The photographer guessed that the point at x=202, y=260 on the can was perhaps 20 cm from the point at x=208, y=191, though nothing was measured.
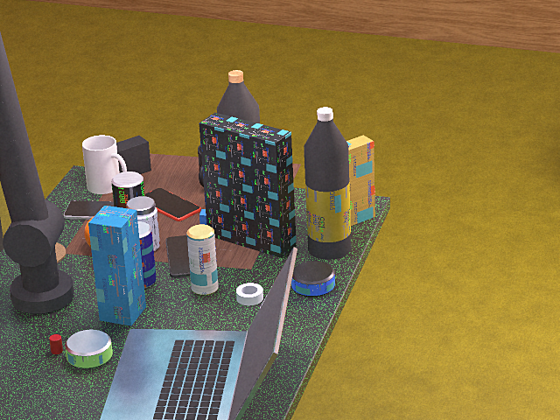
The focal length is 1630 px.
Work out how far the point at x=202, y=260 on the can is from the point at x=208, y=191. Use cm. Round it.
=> 23
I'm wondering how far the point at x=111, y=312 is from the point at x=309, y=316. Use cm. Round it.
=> 38
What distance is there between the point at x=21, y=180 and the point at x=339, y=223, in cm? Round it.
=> 64
